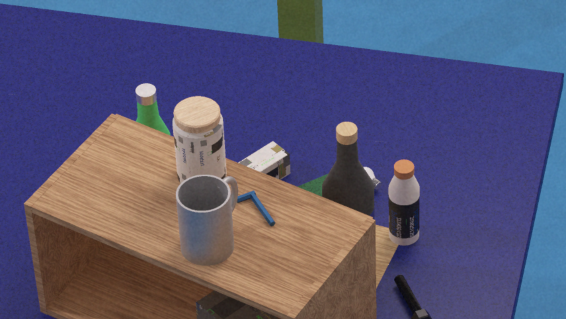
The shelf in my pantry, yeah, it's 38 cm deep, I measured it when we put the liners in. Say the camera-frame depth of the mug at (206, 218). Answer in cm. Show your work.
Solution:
True size ≈ 7.4 cm
Edge pixels: (178, 220), (232, 220)
Apparent size = 232 − 178 = 54 px
Focal length ≈ 2450 px
Distance = focal length × true size ÷ apparent size = 2450 × 7.4 ÷ 54 = 335.7 cm
